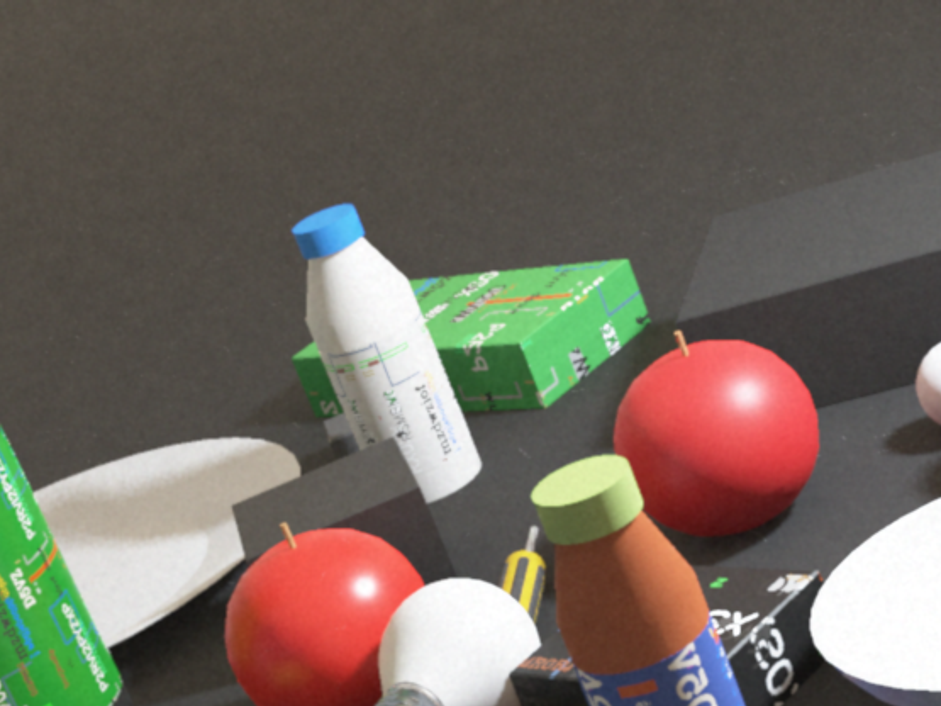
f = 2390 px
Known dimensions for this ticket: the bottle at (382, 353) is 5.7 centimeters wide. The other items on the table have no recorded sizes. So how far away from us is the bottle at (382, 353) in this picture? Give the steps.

Real size = 5.7 cm (your figure)
Endpoints: (328, 376), (427, 335)
Size in the image = √((427 − 328)² + (376 − 335)²) = 107 px
Distance from the camera = focal length × real size / size in the image = 2390 × 5.7 / 107 = 127.3 cm
